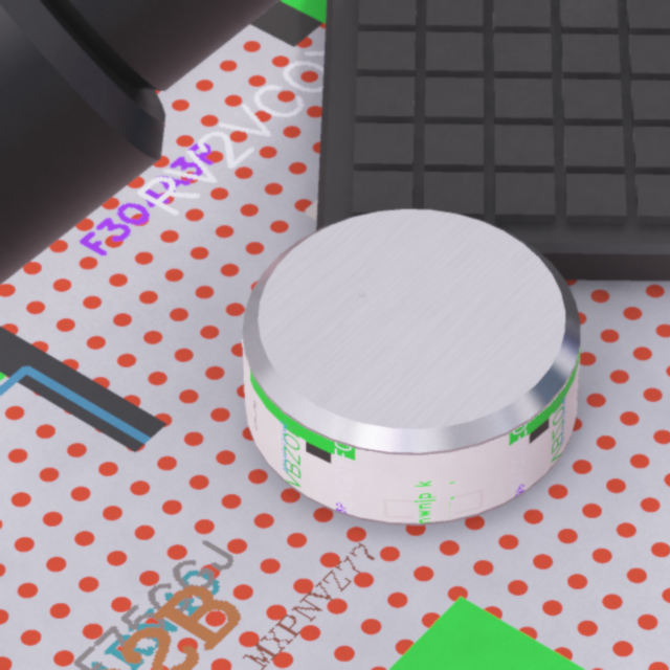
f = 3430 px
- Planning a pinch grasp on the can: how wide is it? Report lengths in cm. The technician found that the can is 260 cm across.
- Roughly 8.3 cm. The 260 cm figure must have the wrong number or unit.
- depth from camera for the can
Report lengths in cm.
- Approximately 84.6 cm.
